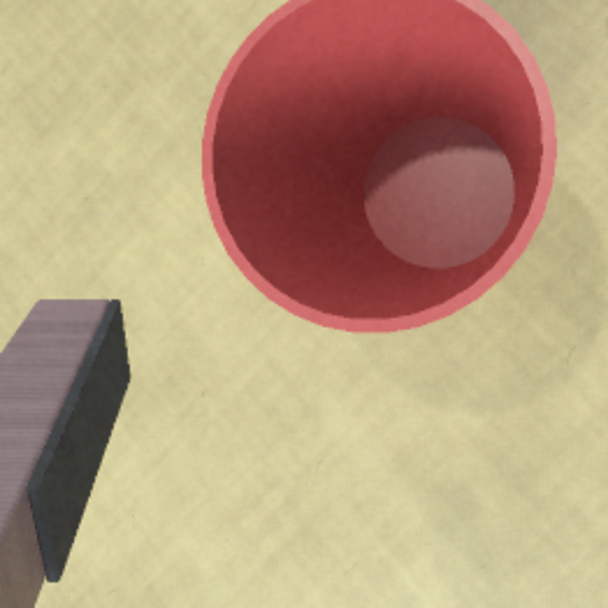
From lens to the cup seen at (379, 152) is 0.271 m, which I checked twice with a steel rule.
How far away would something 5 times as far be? 1.355 m
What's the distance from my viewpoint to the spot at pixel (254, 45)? 0.182 m
